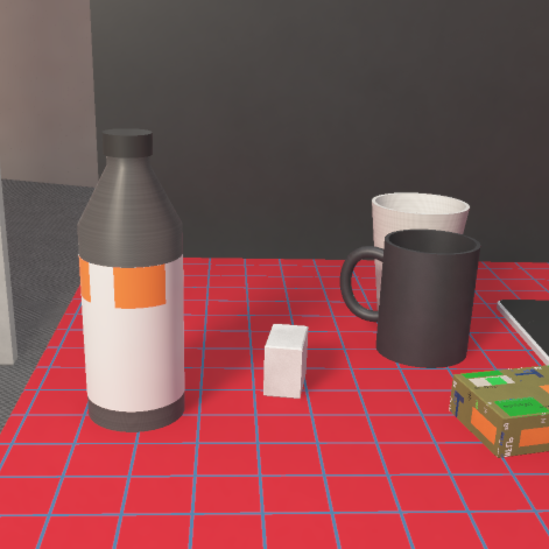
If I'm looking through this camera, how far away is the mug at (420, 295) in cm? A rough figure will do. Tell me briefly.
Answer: It's about 61 cm away.
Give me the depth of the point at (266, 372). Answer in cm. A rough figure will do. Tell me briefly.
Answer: The depth is 57 cm.
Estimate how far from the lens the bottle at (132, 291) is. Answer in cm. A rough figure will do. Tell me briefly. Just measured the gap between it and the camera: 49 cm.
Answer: You said it's 49 cm.
